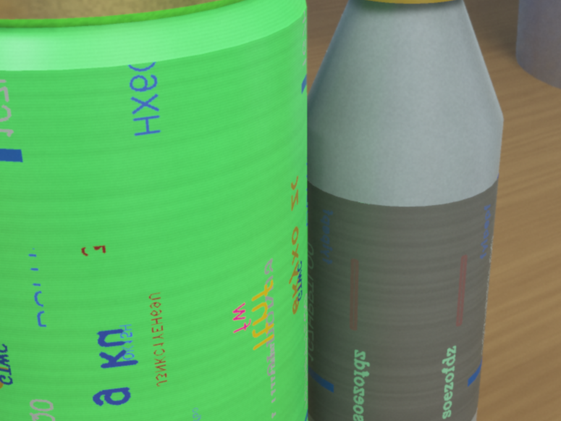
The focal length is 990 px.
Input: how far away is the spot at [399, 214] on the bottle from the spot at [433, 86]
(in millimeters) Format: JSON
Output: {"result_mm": 30}
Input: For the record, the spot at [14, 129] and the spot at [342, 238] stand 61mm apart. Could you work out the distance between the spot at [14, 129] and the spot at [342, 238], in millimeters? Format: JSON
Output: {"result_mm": 61}
